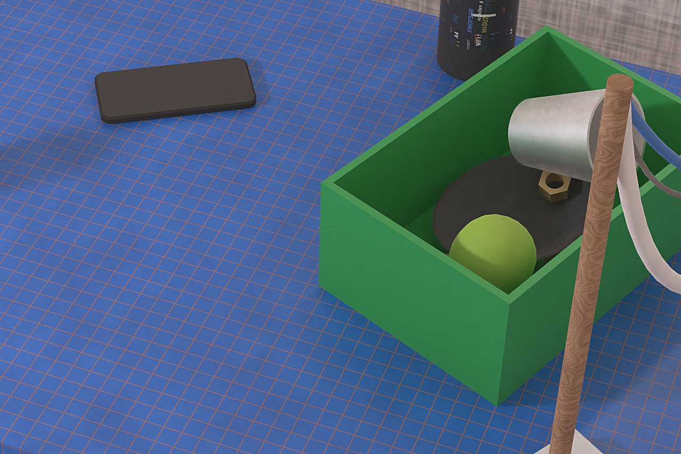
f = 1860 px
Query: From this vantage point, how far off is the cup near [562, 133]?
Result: 1.55 m
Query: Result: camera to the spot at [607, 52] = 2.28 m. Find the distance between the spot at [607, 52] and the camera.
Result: 2.28 m
